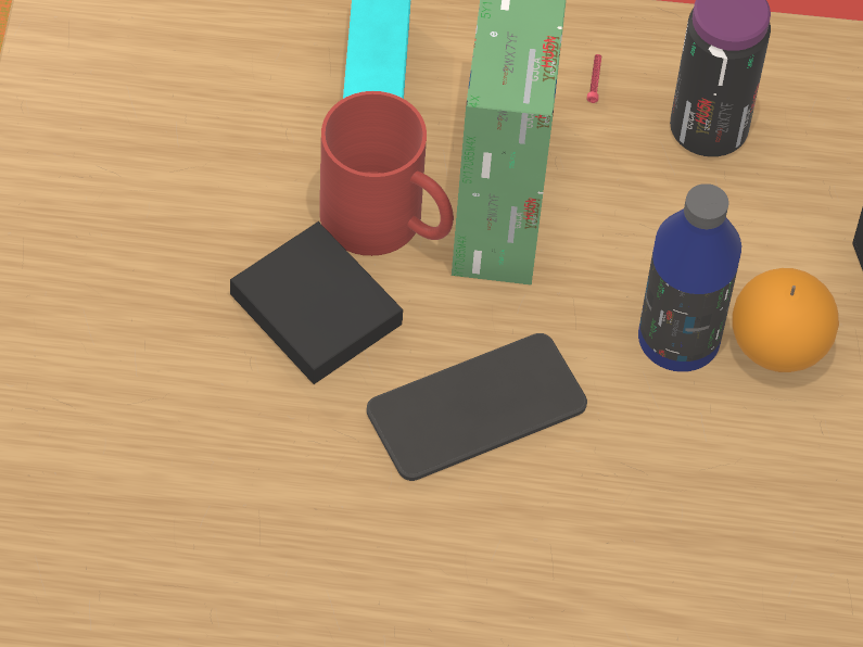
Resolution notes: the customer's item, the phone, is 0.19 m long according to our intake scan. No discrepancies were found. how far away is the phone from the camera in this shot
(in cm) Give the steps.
Physical size = 19.0 cm (your figure)
Edges: (382, 443), (569, 368)
Size in pixels = √((569 − 382)² + (443 − 368)²) = 201 px
Focal length ≈ 3100 px
Distance from the camera = focal length × physical size ÷ size in pixels = 3100 × 19.0 ÷ 201 = 293.0 cm
